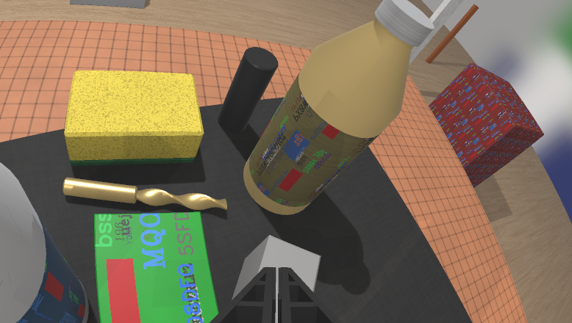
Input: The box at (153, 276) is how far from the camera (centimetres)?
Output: 16.1 cm
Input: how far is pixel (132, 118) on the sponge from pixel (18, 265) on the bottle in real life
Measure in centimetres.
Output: 15.6 cm
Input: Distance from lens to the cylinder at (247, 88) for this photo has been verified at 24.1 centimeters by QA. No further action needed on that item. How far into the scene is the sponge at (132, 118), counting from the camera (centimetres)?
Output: 20.2 cm
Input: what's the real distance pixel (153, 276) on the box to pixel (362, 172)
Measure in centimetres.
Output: 22.9 cm
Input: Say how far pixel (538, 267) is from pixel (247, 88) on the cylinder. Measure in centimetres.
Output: 285.3 cm
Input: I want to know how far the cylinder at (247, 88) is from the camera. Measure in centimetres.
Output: 24.1 cm
